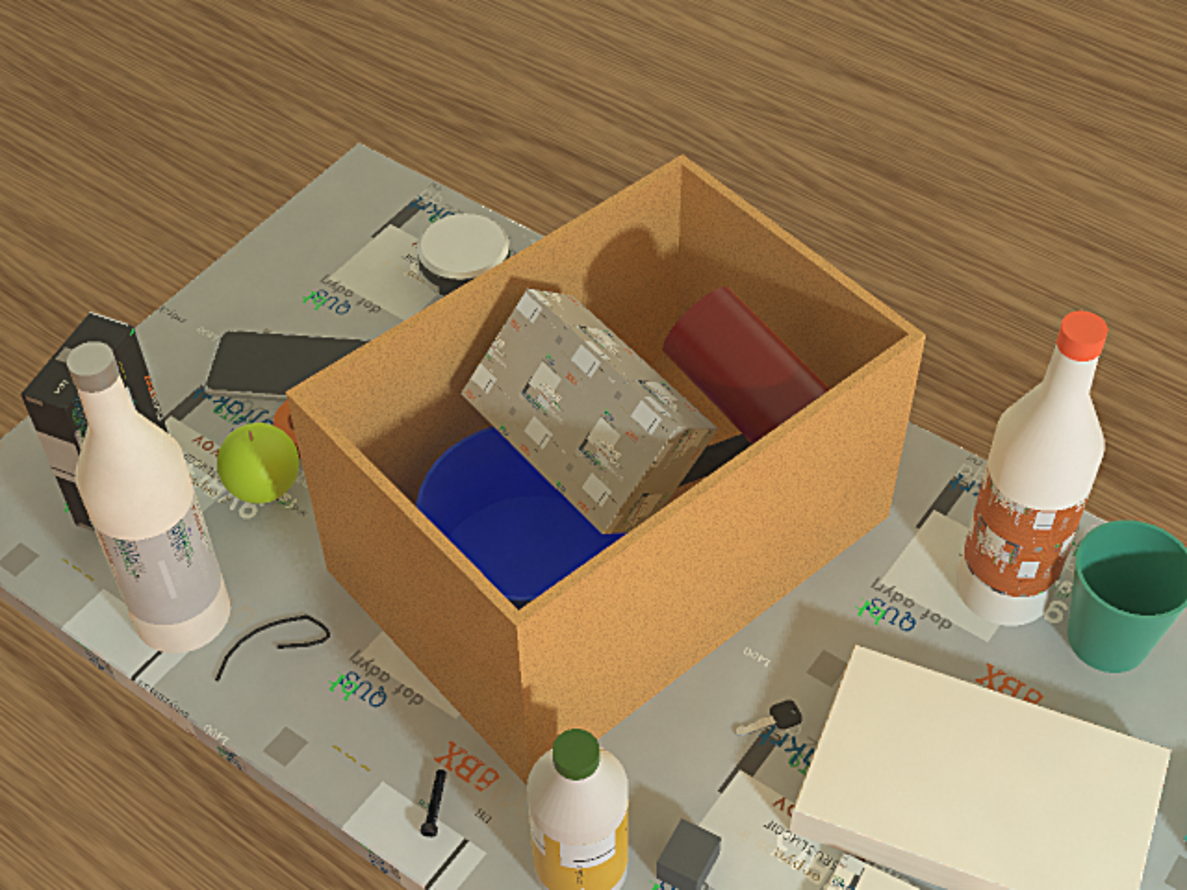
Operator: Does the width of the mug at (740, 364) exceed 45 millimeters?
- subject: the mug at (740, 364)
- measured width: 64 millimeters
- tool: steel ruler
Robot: Yes.
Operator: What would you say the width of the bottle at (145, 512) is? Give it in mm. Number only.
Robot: 70
